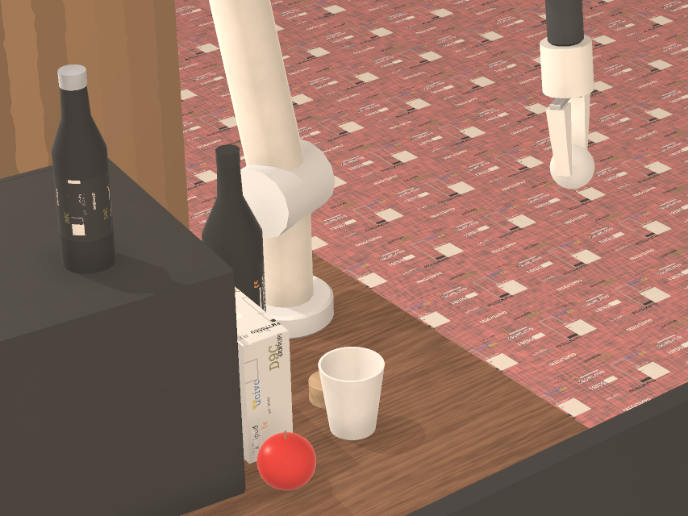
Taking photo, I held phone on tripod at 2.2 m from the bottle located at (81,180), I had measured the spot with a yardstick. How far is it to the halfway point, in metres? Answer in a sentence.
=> It works out to 1.1 m.
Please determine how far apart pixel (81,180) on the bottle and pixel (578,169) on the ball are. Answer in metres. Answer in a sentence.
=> The distance from pixel (81,180) on the bottle to pixel (578,169) on the ball is 0.57 m.
